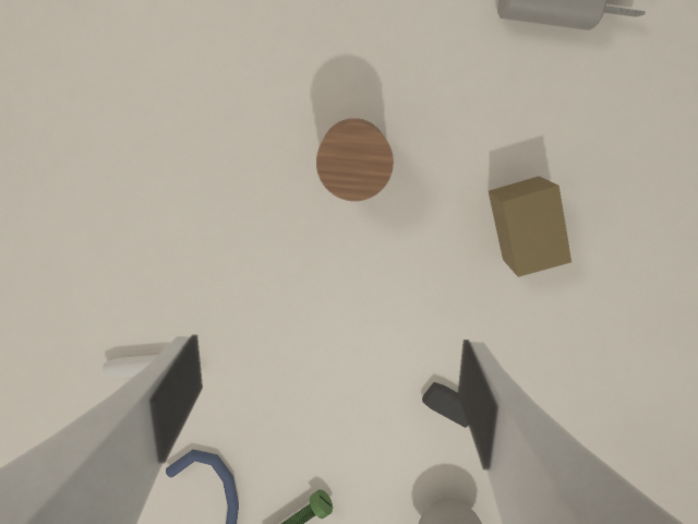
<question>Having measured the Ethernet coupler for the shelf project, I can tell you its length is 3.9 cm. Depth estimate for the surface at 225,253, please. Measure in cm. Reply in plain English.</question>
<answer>The depth of the surface at 225,253 is 25.5 cm.</answer>
